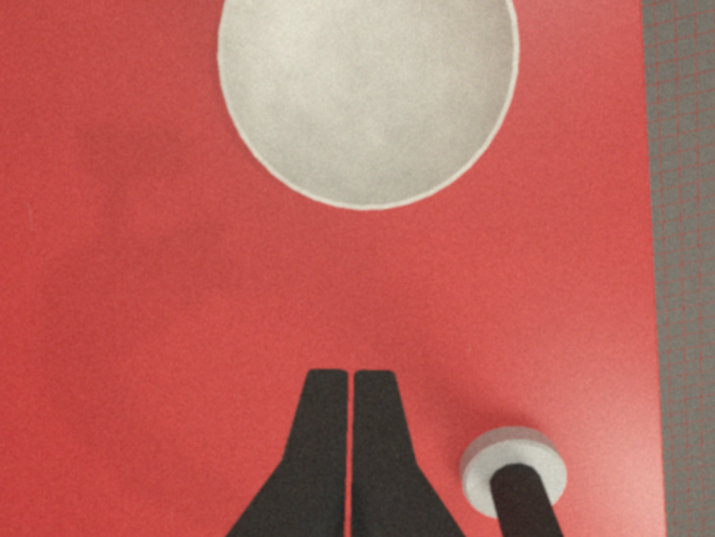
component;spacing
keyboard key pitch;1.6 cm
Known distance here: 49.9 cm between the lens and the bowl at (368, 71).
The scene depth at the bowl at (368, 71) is 49.9 cm.
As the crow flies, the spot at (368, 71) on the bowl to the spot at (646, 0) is 146.4 cm.
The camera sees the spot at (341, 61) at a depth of 49.6 cm.
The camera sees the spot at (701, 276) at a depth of 189.4 cm.
